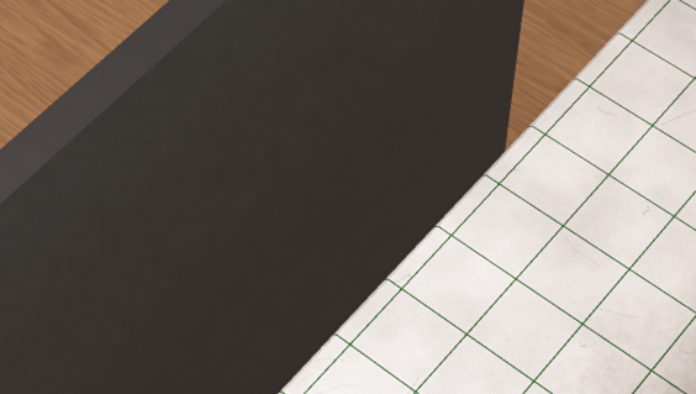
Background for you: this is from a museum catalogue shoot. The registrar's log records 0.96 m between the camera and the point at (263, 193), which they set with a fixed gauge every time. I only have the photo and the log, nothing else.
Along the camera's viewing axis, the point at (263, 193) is 0.96 m out.
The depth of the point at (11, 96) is 2.071 m.
